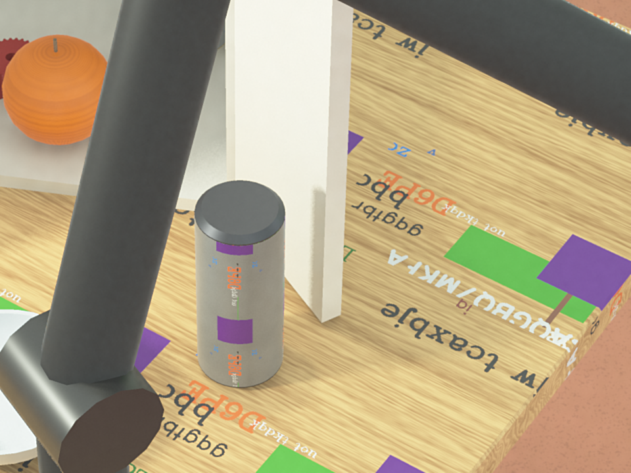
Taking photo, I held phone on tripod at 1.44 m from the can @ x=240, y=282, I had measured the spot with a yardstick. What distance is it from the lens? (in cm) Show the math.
Depth ≈ 144.0 cm, as given
Answer: 144.0 cm
